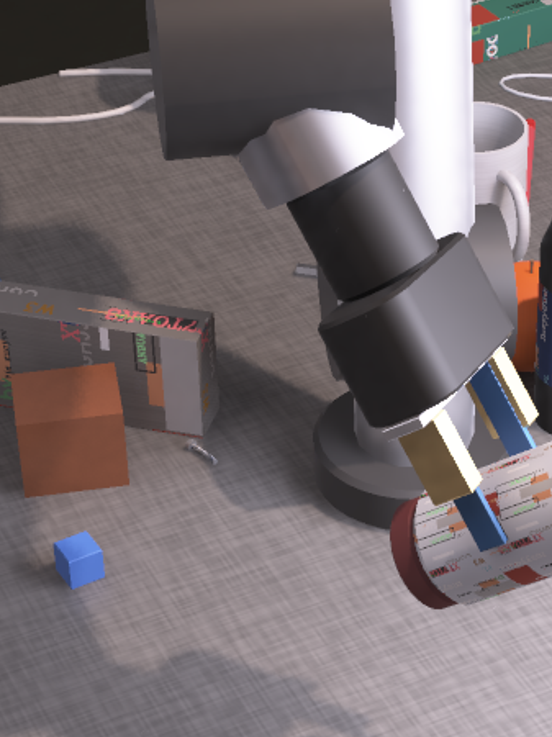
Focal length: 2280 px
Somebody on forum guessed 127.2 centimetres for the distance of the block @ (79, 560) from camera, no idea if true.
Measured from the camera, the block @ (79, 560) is 144.4 centimetres away.
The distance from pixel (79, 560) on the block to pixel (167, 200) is 47.2 centimetres.
